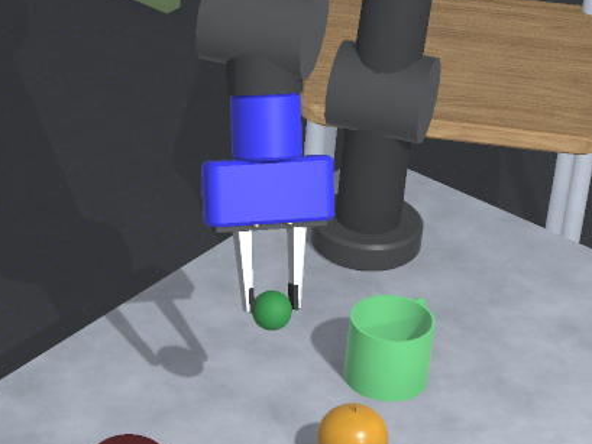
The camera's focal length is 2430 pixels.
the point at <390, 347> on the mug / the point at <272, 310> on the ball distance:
0.19 m
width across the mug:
0.09 m
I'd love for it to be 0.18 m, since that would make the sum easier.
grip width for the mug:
0.09 m
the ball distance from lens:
2.38 m
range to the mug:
2.51 m
